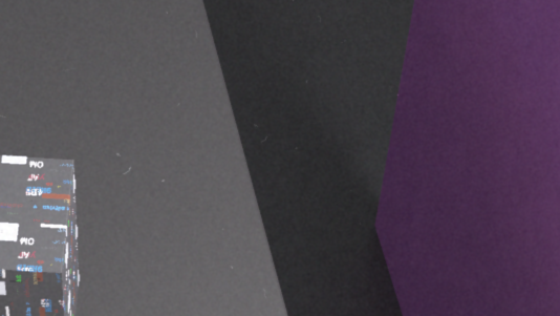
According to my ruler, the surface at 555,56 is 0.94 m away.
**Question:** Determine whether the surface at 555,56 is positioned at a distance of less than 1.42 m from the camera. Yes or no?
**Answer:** Yes

